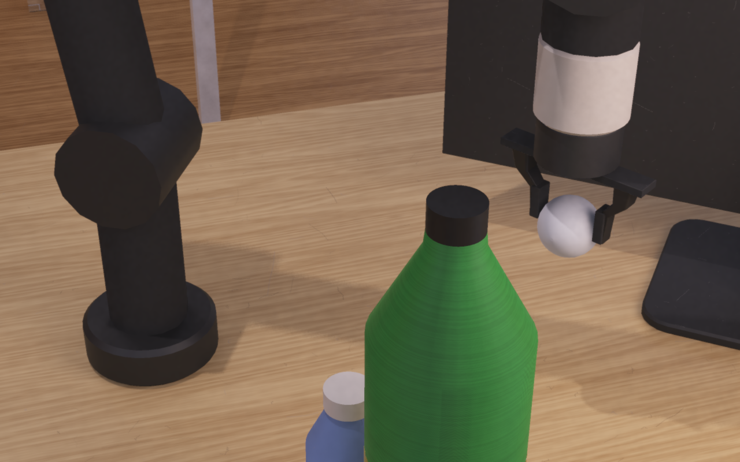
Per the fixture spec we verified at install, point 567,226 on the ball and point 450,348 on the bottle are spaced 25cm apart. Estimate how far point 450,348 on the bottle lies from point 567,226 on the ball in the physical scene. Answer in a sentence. I get 25cm.
